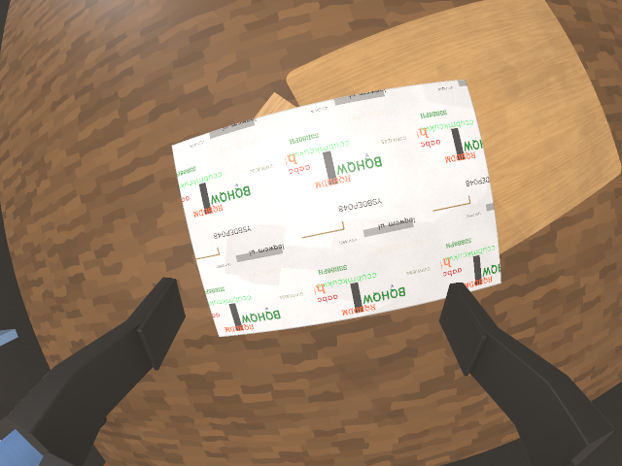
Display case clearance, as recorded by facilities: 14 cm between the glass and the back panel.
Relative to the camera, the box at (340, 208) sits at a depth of 15 cm.
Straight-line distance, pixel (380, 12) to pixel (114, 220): 32 cm.
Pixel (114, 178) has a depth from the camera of 26 cm.
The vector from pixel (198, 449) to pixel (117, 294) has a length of 22 cm.
